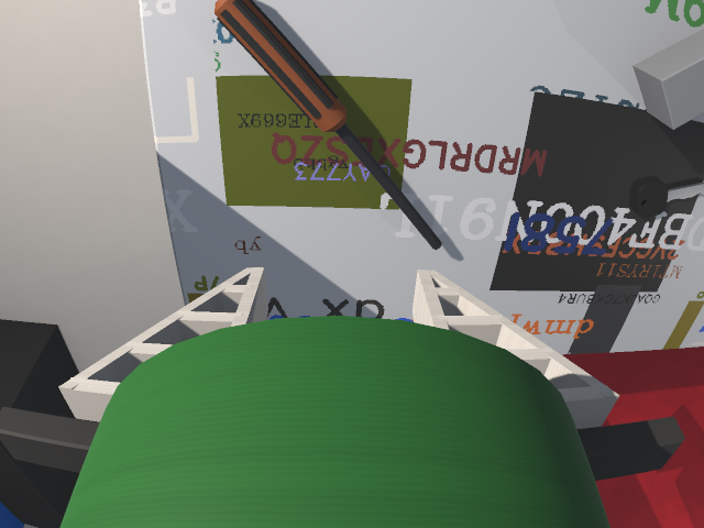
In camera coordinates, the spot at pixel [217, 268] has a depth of 24.8 cm.
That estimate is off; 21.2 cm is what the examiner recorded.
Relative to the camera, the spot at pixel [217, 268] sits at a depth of 21.2 cm.
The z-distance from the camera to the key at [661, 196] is 18.9 cm.
